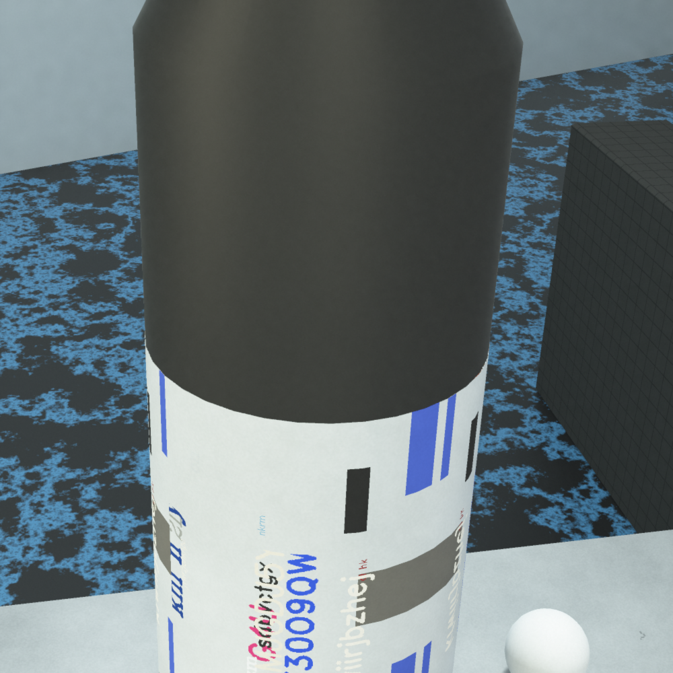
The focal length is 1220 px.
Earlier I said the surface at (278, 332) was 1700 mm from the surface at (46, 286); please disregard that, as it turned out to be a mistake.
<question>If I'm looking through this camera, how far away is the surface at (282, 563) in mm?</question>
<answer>about 295 mm</answer>
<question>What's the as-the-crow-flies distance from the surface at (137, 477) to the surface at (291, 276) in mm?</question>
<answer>about 1663 mm</answer>
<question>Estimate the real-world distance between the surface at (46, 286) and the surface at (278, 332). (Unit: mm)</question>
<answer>about 2249 mm</answer>
